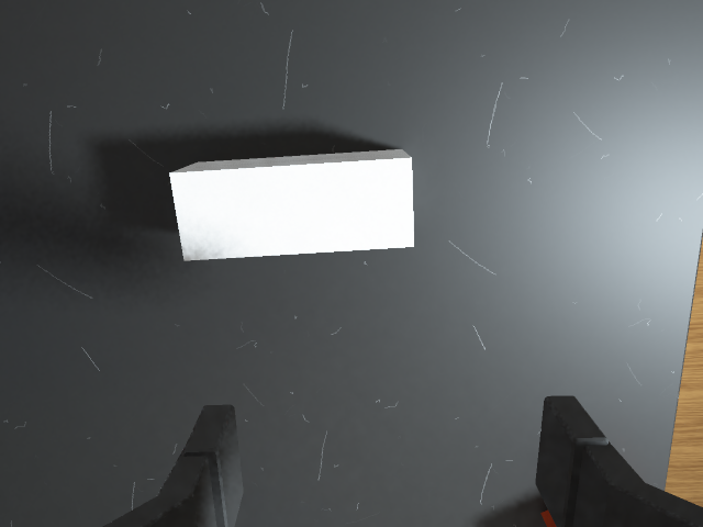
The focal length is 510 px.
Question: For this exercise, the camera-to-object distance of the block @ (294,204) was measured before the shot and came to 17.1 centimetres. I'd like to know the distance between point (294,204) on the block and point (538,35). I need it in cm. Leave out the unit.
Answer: 10.8

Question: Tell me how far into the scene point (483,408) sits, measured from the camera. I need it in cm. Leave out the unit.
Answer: 23.2

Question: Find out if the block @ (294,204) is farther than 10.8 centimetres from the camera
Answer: yes

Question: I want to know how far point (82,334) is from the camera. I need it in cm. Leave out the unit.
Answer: 22

